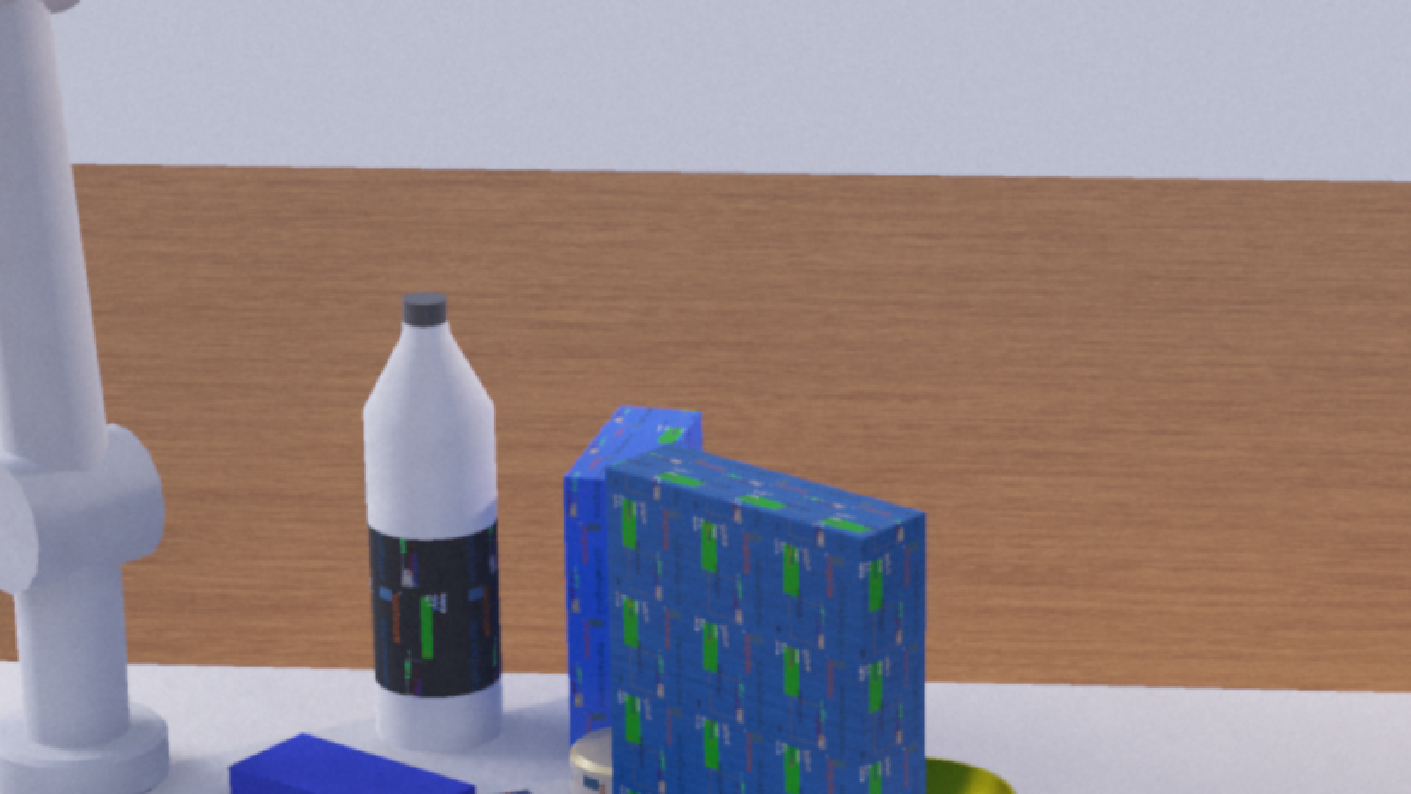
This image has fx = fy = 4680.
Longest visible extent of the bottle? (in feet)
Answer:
1 foot
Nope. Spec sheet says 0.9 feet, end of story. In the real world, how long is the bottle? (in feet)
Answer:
0.9 feet
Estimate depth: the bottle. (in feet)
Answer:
8.9 feet
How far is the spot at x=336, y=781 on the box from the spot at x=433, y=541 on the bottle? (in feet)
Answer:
0.5 feet
